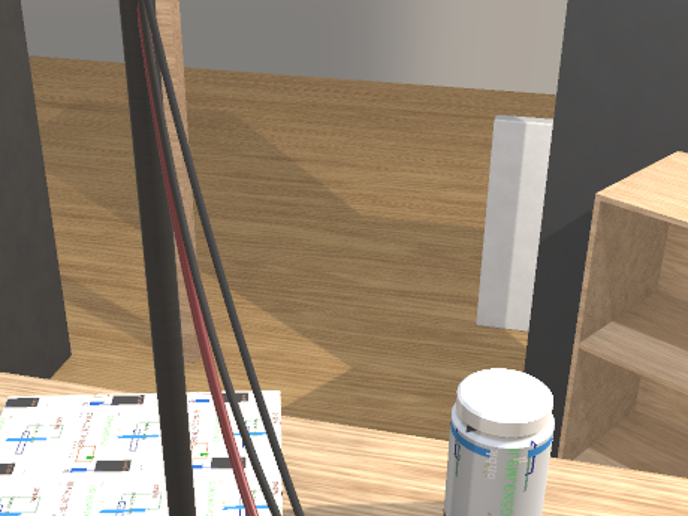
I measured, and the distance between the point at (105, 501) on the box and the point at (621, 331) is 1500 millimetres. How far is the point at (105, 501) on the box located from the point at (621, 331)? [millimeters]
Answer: 1500 millimetres
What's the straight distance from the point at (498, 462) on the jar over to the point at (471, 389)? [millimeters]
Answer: 63 millimetres
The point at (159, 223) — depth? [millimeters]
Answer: 525 millimetres
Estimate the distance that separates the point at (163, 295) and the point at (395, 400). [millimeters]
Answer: 2508 millimetres
